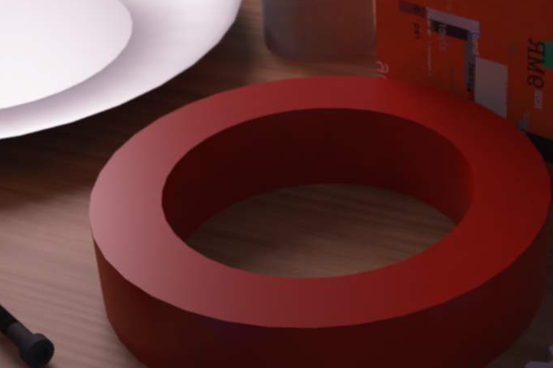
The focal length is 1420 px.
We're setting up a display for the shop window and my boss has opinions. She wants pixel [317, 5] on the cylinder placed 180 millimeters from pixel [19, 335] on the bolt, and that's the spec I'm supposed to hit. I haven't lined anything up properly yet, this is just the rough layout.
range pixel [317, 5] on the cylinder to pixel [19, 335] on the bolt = 159 millimeters
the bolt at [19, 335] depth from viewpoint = 333 millimeters
